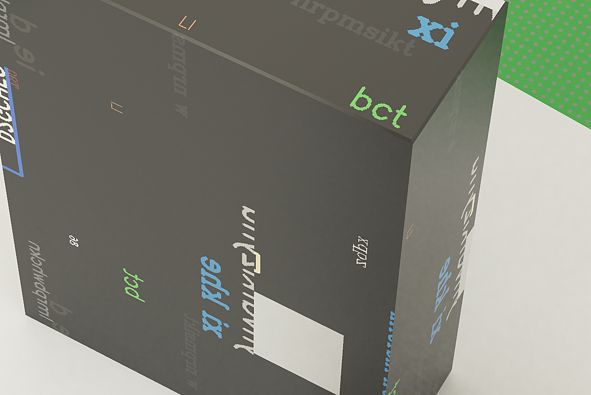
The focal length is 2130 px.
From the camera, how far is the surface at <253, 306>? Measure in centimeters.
Around 71.1cm
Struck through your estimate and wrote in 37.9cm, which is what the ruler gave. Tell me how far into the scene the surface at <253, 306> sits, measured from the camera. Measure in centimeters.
37.9cm
